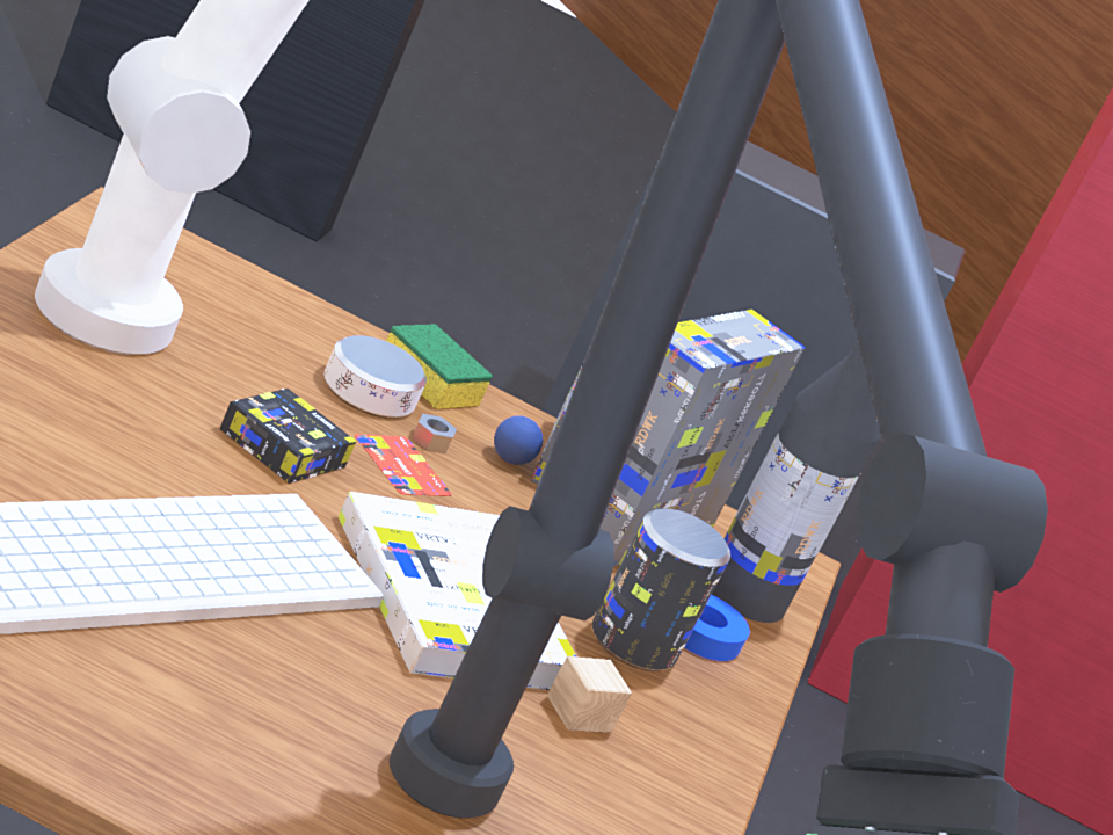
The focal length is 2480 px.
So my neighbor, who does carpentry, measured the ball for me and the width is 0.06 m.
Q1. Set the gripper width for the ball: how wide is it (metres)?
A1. 0.06

